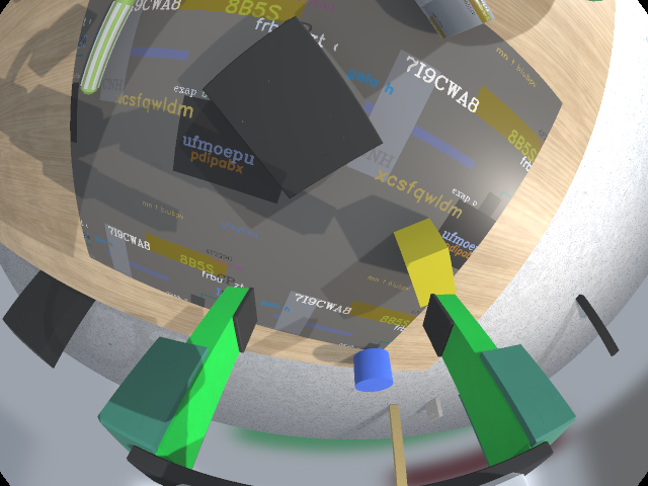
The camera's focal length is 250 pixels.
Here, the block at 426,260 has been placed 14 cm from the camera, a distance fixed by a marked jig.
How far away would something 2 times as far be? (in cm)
28 centimeters
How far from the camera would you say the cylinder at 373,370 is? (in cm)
23.8 centimeters
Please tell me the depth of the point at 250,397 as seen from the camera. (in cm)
208 centimeters
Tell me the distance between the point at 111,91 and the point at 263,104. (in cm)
12.9 centimeters
